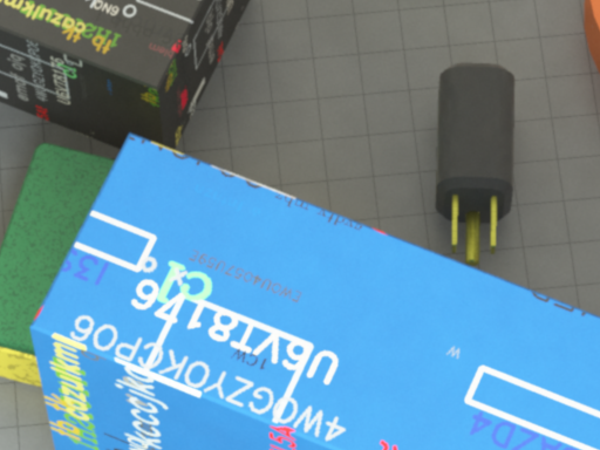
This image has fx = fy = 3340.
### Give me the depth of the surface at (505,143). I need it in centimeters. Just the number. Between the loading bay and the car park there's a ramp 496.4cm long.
109.8

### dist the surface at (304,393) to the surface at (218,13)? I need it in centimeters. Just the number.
33.1

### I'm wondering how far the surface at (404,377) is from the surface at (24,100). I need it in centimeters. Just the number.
35.1

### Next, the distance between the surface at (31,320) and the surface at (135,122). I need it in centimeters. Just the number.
8.1

